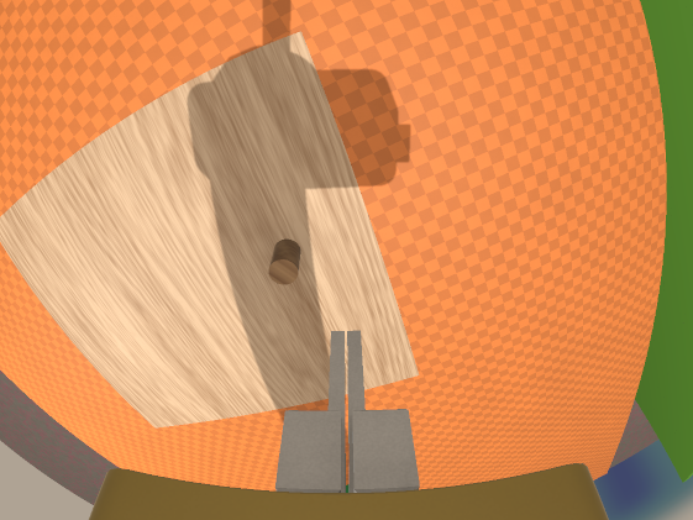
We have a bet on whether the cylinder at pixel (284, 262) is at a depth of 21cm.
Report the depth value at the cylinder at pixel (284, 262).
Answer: 22.7cm
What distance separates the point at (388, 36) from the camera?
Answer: 18.5cm
